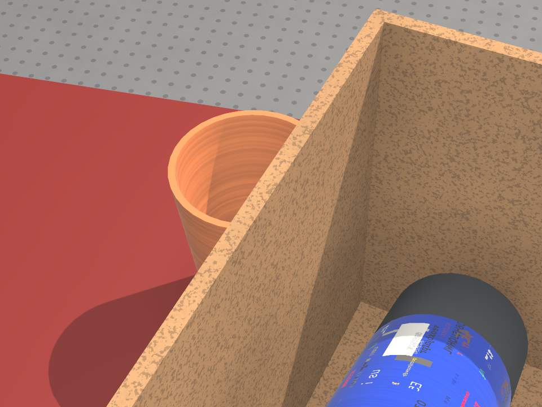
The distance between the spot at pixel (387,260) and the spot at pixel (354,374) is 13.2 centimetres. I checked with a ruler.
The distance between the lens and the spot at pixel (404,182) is 53.5 centimetres.
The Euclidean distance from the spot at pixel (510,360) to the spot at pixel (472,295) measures 4.1 centimetres.
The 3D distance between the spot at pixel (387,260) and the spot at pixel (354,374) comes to 13.2 centimetres.
